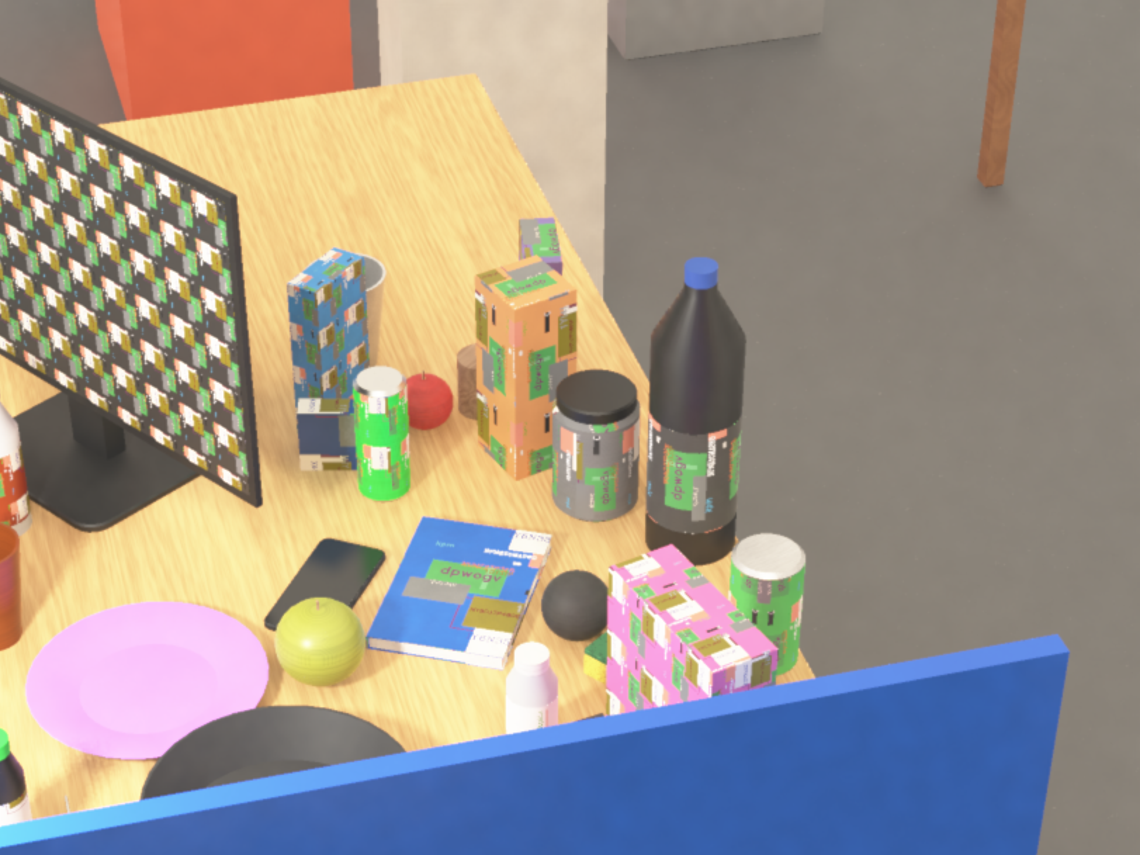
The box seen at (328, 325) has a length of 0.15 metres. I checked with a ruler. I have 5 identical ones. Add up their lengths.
0.75 metres
